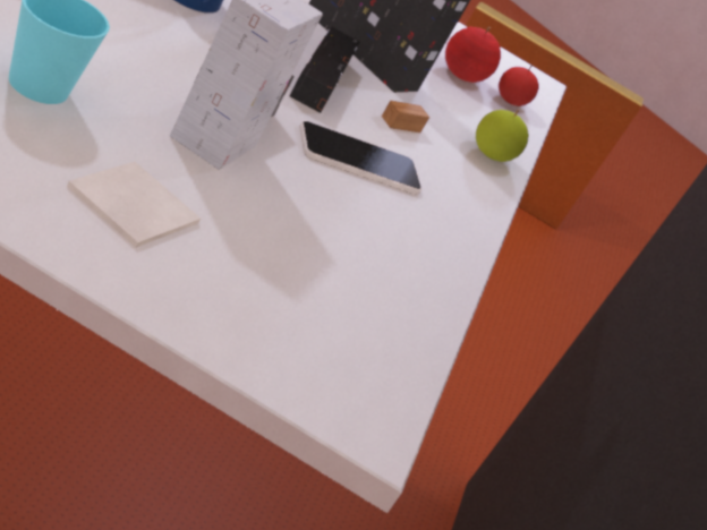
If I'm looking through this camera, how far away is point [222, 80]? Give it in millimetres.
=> Roughly 1202 mm.
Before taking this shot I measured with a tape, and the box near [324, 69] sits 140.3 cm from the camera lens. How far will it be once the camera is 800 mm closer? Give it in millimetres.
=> 603 mm.
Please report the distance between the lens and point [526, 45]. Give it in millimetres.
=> Roughly 3086 mm.
